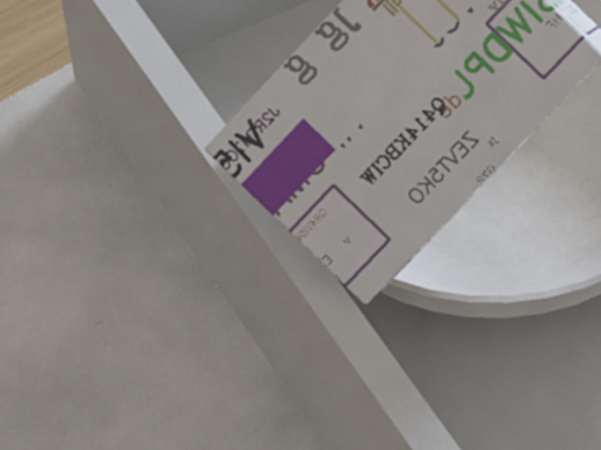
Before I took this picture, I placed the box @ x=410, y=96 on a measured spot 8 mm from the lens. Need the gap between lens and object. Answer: 8 mm can't be right. It looks like about 973 mm.
